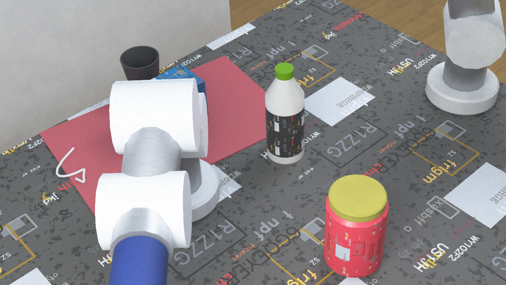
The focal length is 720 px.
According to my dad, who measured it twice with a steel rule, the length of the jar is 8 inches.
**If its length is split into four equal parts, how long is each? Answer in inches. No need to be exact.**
2 inches.

